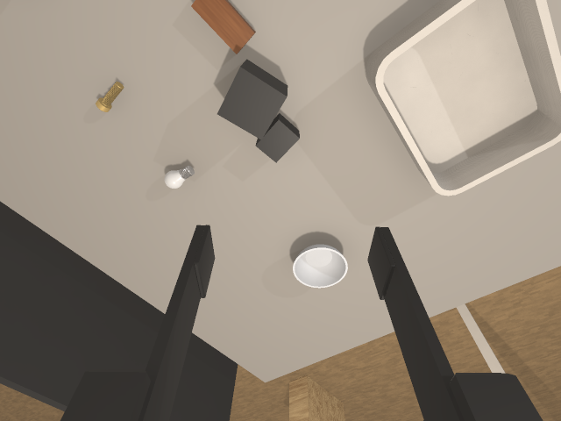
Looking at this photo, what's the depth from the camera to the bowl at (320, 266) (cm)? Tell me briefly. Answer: The camera is 50 cm from the bowl at (320, 266).
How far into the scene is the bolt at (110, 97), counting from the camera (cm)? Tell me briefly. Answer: Around 35.6 cm.
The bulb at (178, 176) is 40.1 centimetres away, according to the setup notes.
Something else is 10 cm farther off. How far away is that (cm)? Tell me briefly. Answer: That would be 50.1 cm.
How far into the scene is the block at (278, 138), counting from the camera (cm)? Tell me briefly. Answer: It's 36.1 cm away.
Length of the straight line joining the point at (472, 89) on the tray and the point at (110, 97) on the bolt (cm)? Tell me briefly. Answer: Straight line: 41.2 cm.
